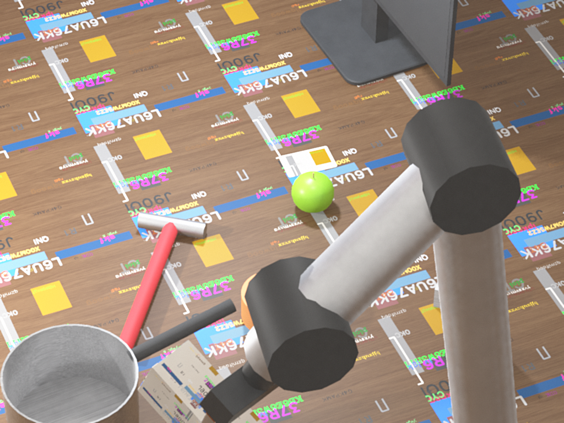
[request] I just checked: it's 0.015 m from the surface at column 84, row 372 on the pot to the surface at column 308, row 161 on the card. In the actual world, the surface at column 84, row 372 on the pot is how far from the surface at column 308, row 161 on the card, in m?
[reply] It looks closer to 0.6 m, so I'd double-check that 0.015 m.
